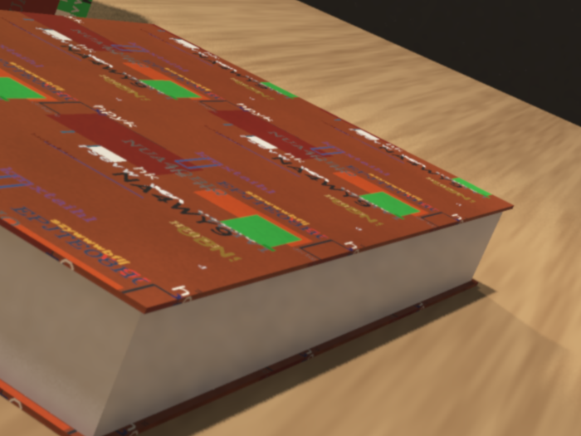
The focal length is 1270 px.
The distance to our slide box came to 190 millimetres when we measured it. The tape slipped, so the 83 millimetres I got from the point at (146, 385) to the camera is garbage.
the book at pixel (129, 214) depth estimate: 201 millimetres
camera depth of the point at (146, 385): 185 millimetres
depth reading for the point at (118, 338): 174 millimetres
